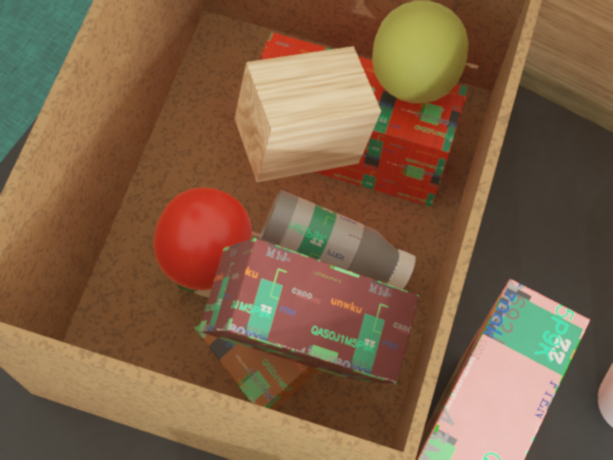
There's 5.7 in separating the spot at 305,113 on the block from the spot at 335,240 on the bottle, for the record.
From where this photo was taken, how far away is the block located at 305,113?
Approx. 35.8 in

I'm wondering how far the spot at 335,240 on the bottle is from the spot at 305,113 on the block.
5.7 in

